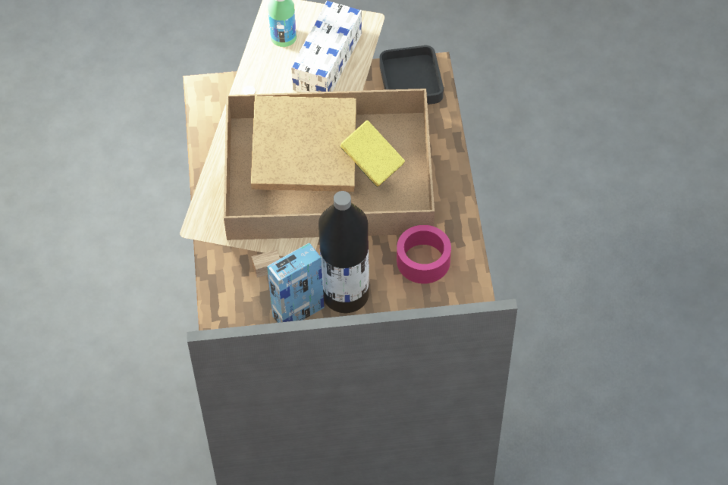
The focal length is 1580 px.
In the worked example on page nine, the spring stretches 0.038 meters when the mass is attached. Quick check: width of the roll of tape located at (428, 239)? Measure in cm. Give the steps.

Distance ≈ 296.6 cm
Edge pixels: (396, 254), (450, 254)
Apparent size = 450 − 396 = 54 px
True size = distance × apparent size / focal length = 296.6 × 54 / 1580 = 10.1 cm
